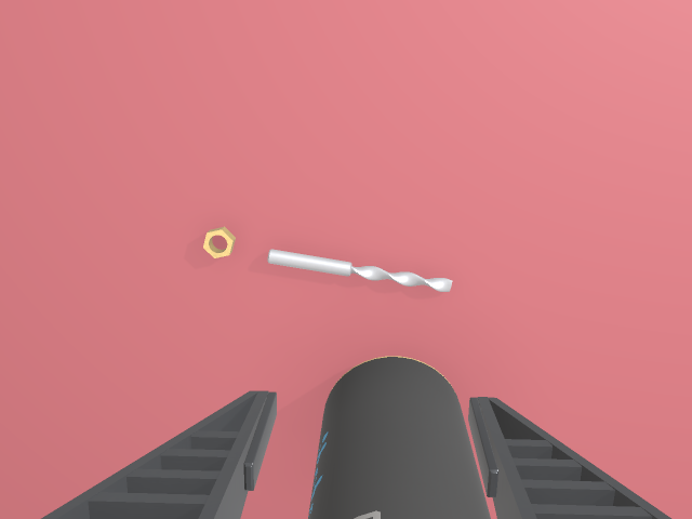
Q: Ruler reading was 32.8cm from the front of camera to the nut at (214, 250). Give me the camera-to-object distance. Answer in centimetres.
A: 32.8cm
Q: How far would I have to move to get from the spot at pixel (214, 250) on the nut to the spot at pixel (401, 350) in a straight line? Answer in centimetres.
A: approximately 10.8cm
